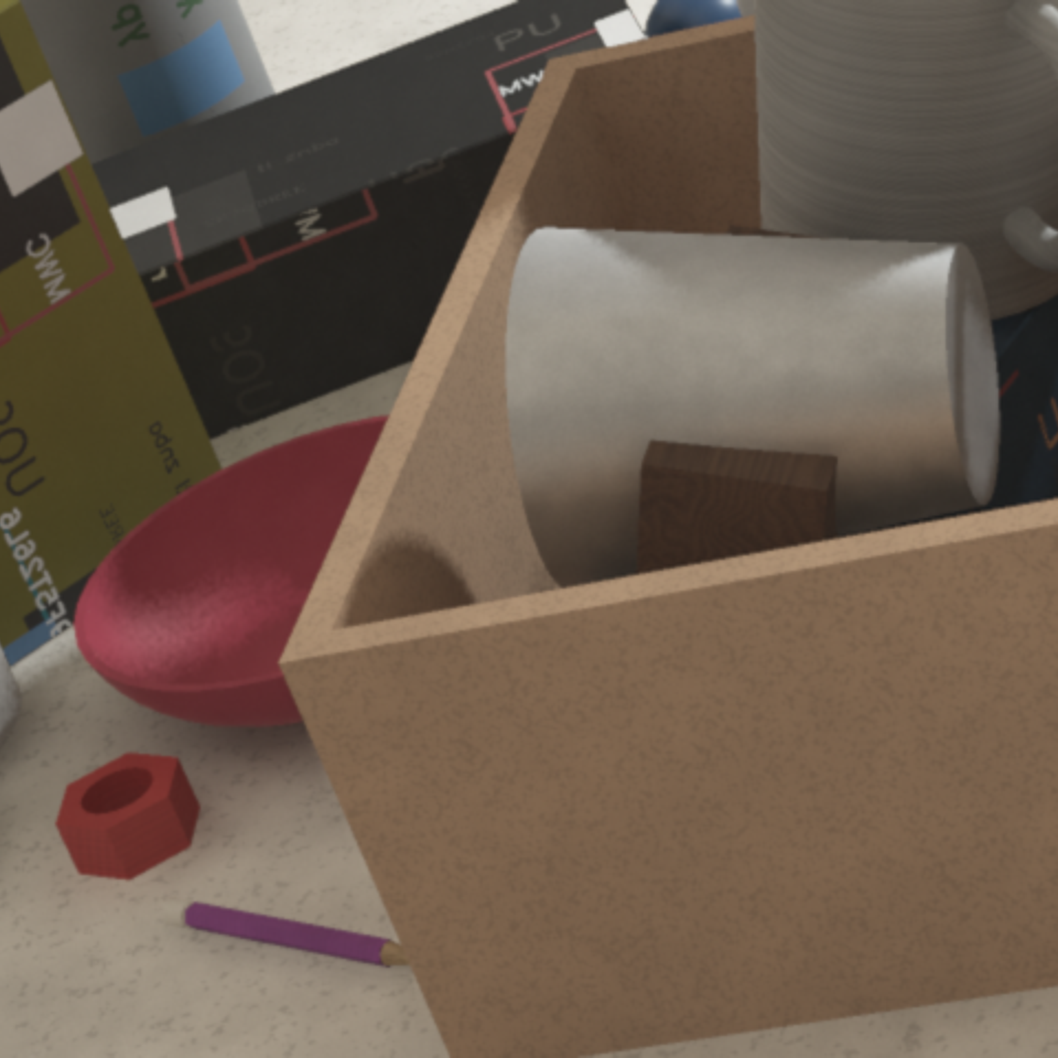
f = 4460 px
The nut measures 4 cm across.
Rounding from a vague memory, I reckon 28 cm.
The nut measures 4 cm across.
